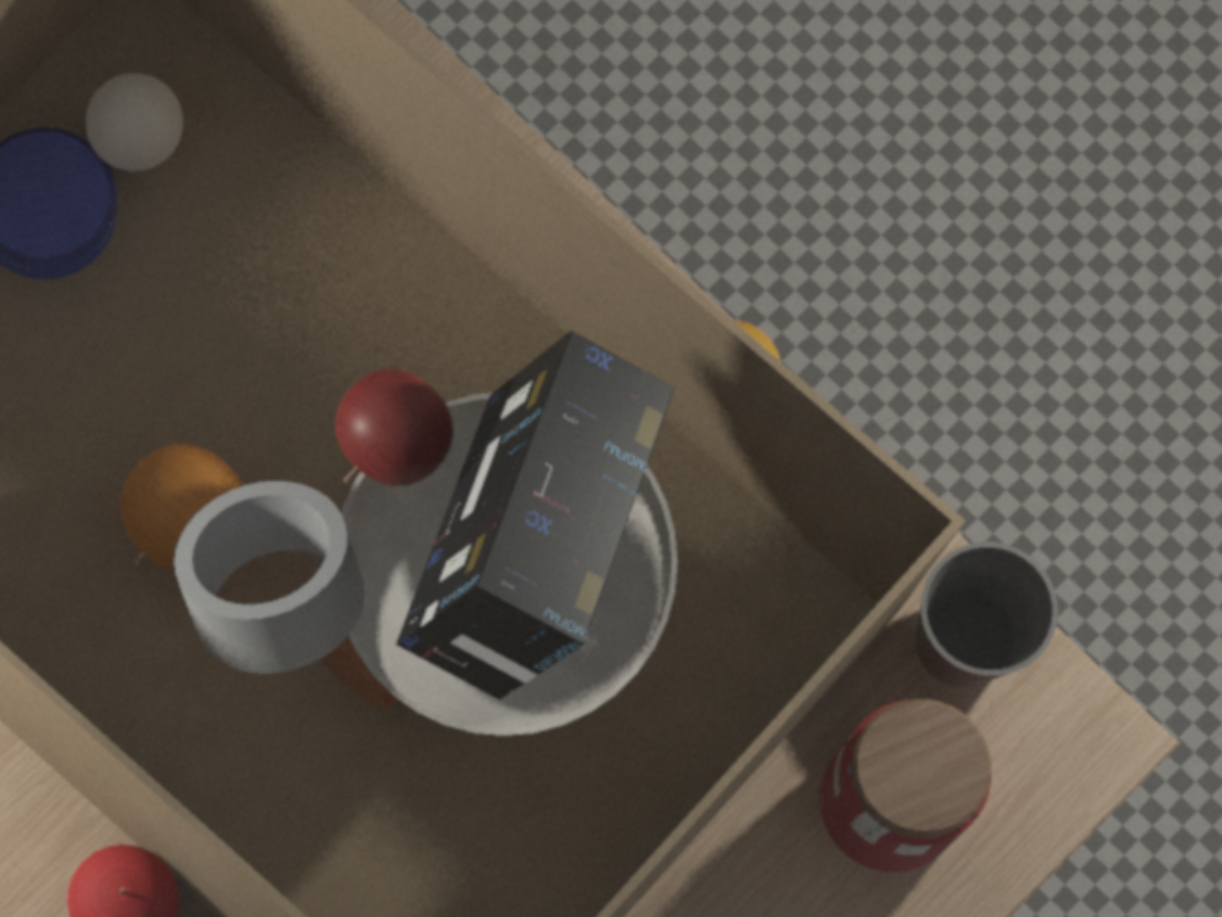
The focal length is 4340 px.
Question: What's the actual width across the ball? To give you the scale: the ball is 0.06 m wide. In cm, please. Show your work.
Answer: Physical size ~ 6.0 cm (given)
There's nothing to calculate: the width is 6.0 cm.
